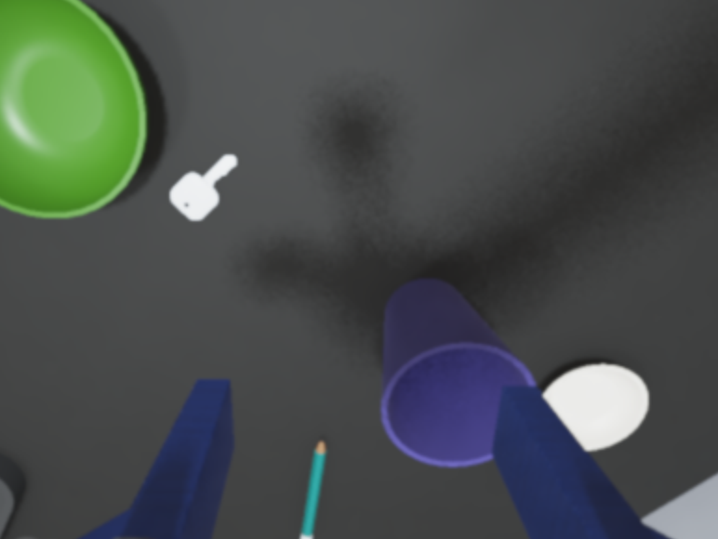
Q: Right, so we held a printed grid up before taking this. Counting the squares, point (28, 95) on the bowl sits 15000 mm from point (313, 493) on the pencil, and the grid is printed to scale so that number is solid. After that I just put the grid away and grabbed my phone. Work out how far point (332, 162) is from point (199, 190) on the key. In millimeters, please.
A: ~89 mm
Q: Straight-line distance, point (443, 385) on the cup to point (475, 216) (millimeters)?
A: ~115 mm
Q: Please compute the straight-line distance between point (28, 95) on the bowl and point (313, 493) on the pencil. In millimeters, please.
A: Roughly 369 mm. The 15000 mm figure must have the wrong number or unit.
